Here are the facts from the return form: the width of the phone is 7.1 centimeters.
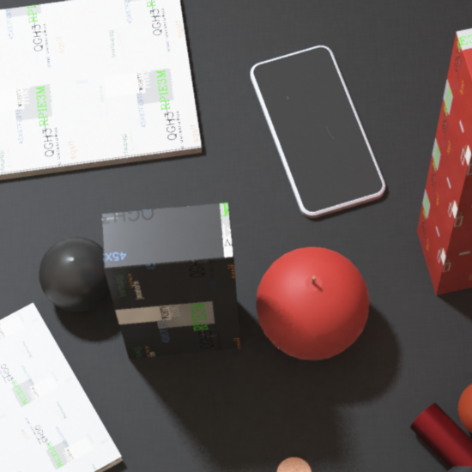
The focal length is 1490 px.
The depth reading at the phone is 120.6 centimeters.
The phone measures 7.1 centimeters across.
